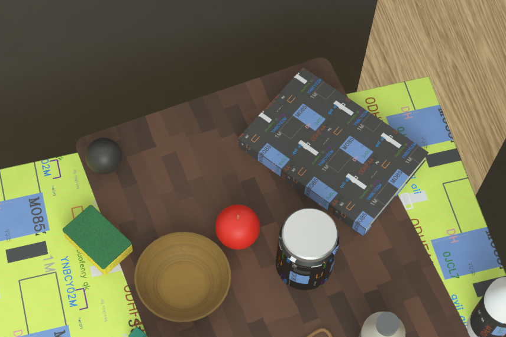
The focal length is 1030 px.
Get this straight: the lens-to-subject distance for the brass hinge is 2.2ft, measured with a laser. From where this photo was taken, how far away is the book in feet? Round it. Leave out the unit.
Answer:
5
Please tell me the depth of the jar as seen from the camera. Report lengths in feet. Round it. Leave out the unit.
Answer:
5
